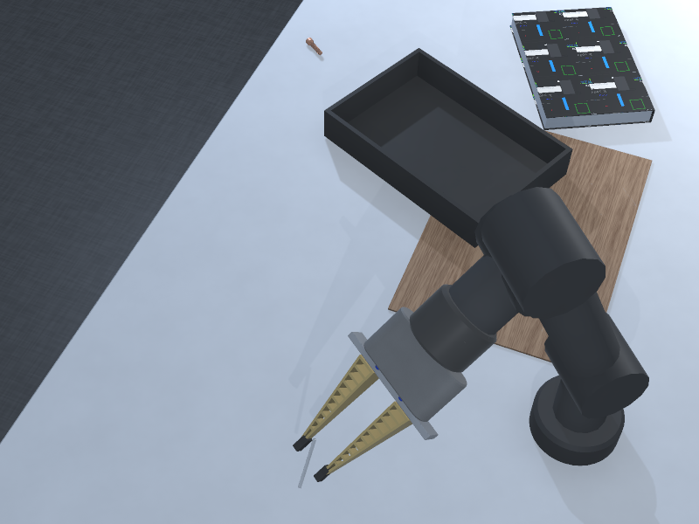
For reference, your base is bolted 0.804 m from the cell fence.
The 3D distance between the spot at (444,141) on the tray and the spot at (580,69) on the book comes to 0.219 m.
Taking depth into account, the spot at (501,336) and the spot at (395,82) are 0.397 m apart.
